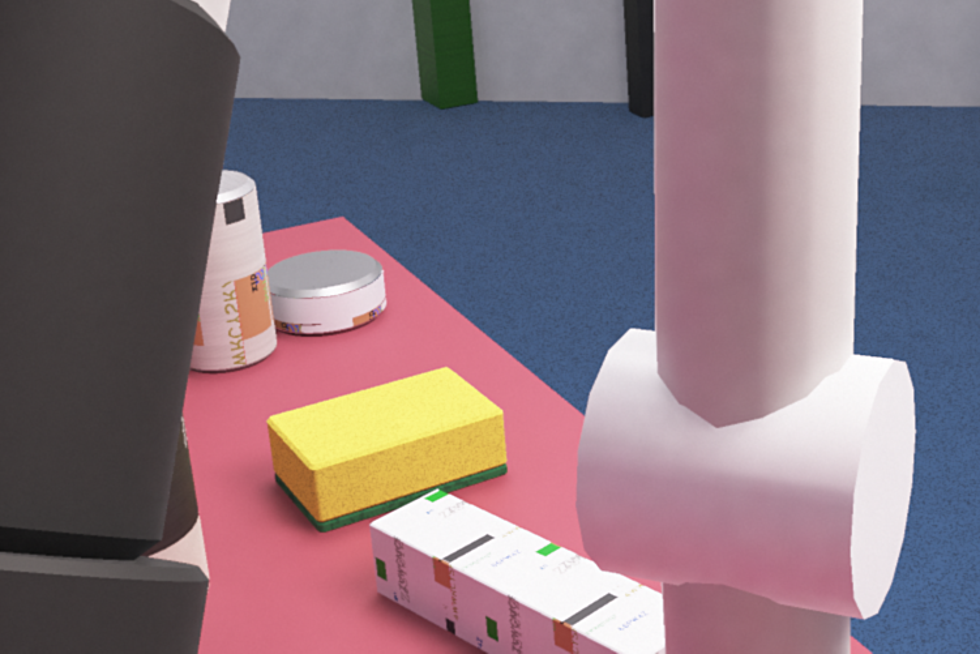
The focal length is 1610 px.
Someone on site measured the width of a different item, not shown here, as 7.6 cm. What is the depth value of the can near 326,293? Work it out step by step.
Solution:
Physical size ≈ 7.7 cm
Edges: (272, 300), (383, 285)
Apparent size = √((383 − 272)² + (300 − 285)²) = 112 px
Distance from the camera = focal length × physical size / apparent size = 1610 × 7.7 / 112 = 110.7 cm
